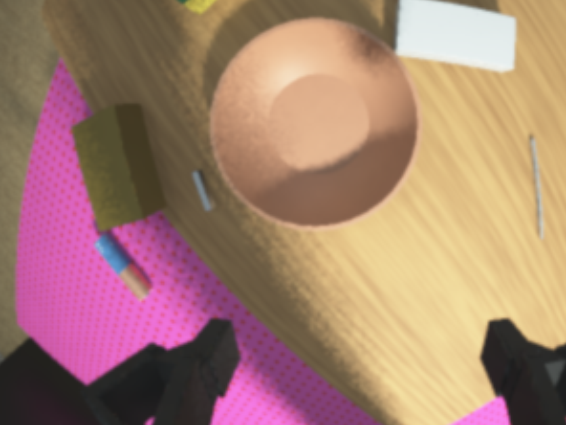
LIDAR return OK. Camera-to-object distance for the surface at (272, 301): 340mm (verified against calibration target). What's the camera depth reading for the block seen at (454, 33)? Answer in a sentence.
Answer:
That's 216mm.
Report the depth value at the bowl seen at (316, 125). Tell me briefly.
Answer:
278mm.
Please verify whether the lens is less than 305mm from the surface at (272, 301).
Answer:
No
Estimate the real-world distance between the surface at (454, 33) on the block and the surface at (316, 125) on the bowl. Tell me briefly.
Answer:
Straight line: 138mm.
